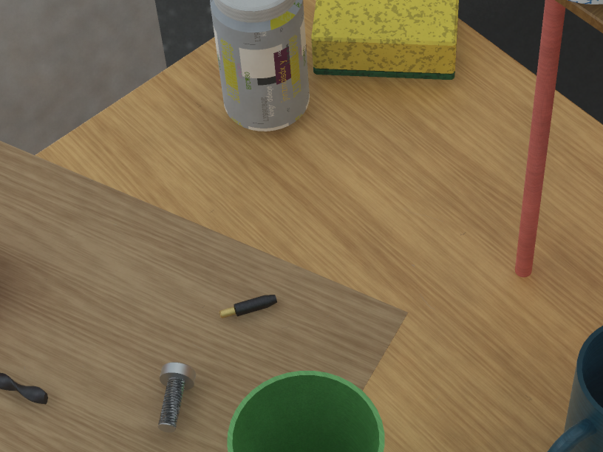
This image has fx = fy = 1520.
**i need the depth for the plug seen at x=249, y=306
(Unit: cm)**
102.1

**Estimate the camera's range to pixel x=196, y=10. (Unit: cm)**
205.5

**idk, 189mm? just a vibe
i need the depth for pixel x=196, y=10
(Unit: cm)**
205.5

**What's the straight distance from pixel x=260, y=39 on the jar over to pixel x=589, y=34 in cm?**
104.8

